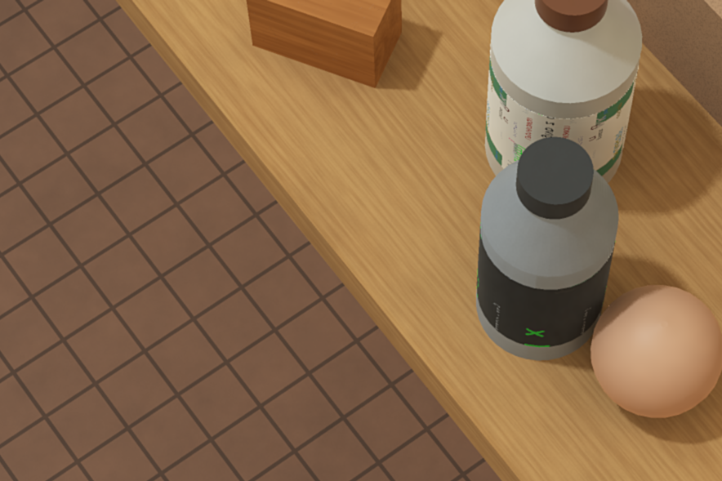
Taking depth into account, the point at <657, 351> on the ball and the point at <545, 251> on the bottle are 6.9 centimeters apart.
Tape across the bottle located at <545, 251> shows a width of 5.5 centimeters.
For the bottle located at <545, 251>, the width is 5.5 centimeters.
